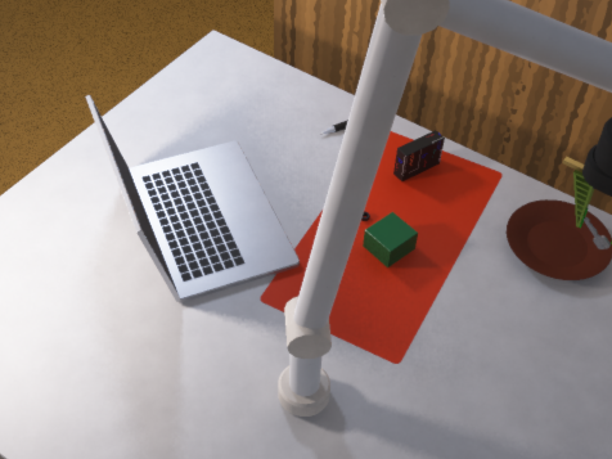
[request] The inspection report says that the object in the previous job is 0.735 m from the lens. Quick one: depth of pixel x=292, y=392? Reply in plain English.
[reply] Roughly 1.35 m.
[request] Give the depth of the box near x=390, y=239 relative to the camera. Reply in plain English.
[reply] Roughly 1.539 m.
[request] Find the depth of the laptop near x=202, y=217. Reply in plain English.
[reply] The depth is 1.602 m.
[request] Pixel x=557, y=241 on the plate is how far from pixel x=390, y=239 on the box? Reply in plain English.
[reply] Somewhere around 0.311 m.
